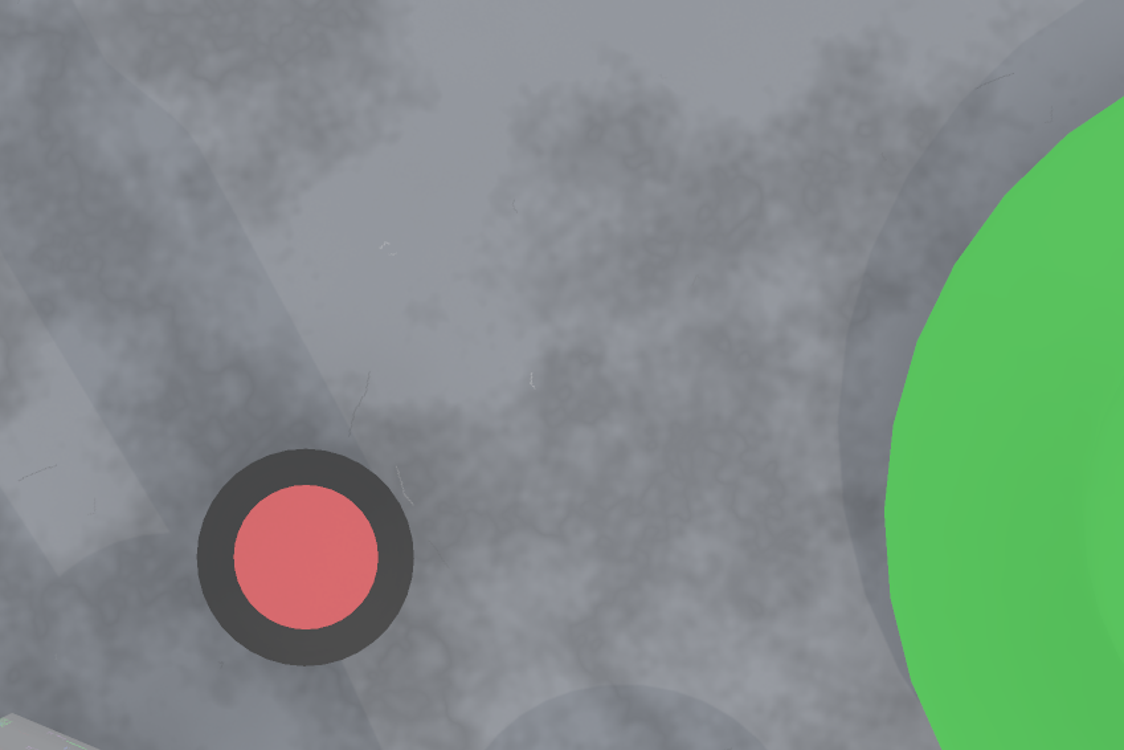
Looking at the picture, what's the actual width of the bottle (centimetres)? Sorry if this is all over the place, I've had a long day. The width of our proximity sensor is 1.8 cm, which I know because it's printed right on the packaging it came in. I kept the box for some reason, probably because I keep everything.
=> around 4.6 cm
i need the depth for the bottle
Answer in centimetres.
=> around 94.2 cm
